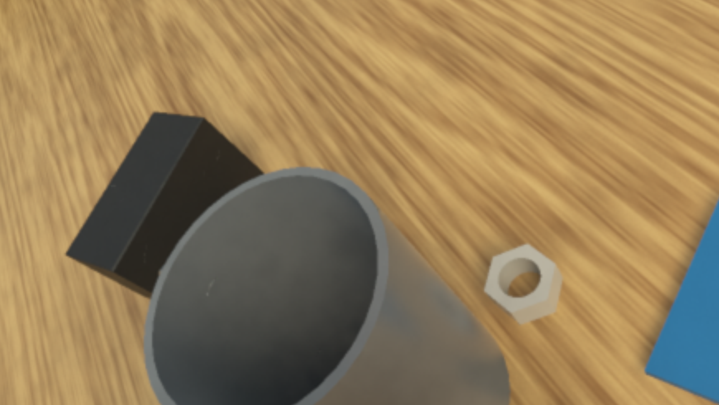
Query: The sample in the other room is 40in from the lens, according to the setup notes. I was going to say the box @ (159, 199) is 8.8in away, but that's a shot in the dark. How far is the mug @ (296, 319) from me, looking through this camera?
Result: The camera is 9.7in from the mug @ (296, 319).
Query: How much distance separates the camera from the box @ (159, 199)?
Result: That's 12.3in.
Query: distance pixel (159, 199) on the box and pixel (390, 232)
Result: About 6.9in apart.
